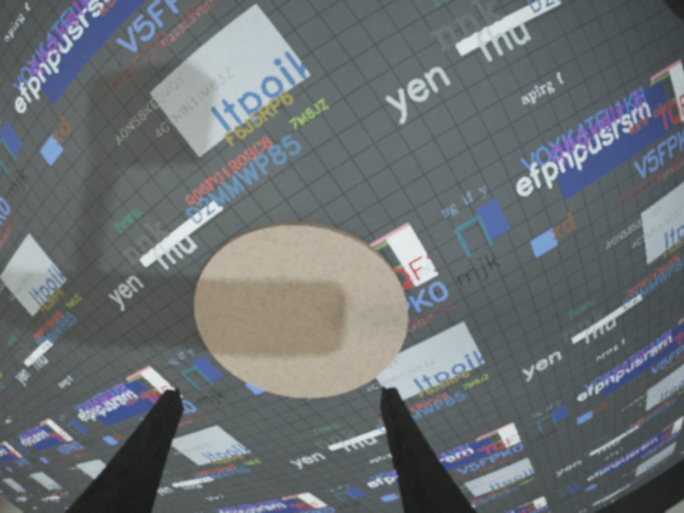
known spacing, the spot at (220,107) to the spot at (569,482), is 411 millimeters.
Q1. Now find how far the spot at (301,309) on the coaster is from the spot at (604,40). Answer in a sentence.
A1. It comes to 183 millimeters.

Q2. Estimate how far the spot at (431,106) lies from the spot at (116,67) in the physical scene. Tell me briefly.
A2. Straight line: 127 millimeters.

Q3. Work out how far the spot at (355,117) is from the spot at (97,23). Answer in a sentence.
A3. I get 115 millimeters.

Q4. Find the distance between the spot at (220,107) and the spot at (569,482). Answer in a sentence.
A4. It comes to 411 millimeters.

